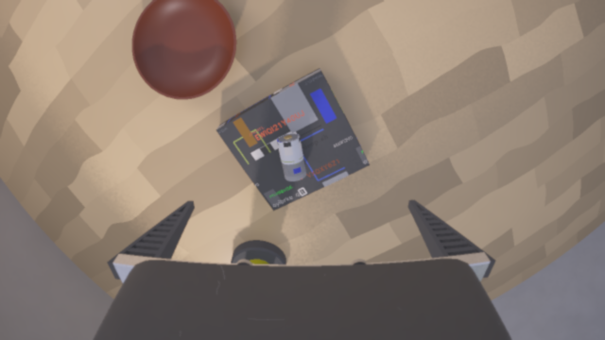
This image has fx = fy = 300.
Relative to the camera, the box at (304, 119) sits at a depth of 34.2 cm.
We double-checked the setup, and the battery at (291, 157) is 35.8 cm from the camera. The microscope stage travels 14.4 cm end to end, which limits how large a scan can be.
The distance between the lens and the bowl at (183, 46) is 33.6 cm.
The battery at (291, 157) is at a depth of 35.8 cm.
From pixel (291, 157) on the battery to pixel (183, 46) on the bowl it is 19.6 cm.
